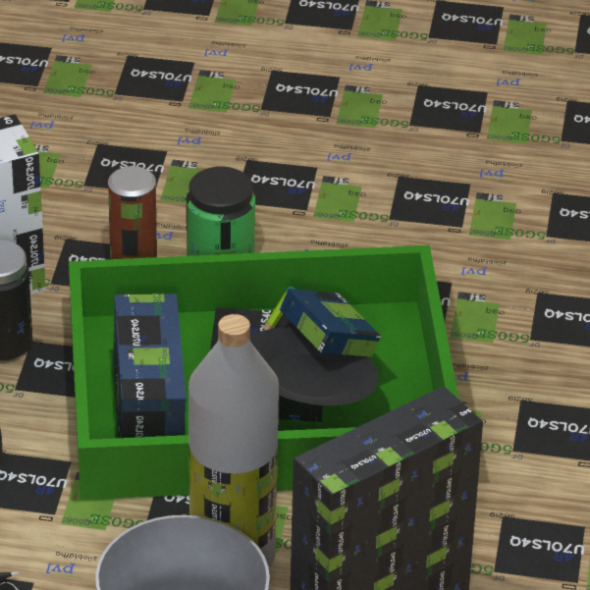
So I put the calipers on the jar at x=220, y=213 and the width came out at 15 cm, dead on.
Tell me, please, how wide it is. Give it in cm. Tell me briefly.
For the jar at x=220, y=213, the width is 15 cm.
